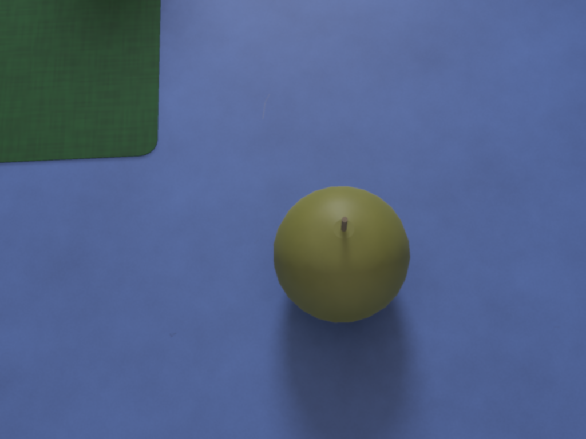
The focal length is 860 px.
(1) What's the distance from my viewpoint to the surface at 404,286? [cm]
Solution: The depth is 42.4cm.
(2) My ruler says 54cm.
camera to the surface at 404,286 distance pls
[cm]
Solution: Depth: 54cm.
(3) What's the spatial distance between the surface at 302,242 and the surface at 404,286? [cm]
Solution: I get 9.4cm.
